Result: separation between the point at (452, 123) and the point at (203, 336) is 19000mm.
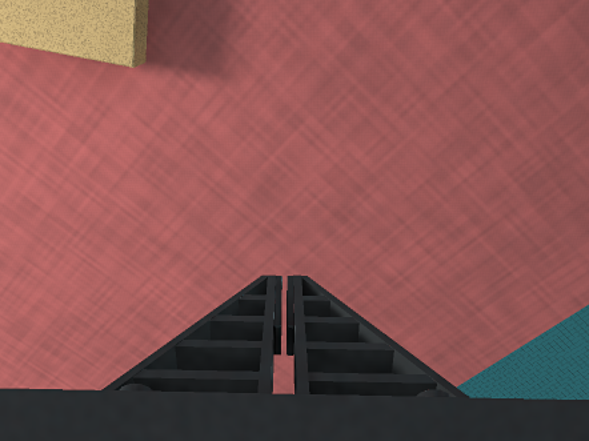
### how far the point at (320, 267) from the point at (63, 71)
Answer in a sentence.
I'd say 210mm.

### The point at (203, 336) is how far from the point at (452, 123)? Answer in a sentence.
It looks closer to 244mm, so I'd double-check that 19000mm.

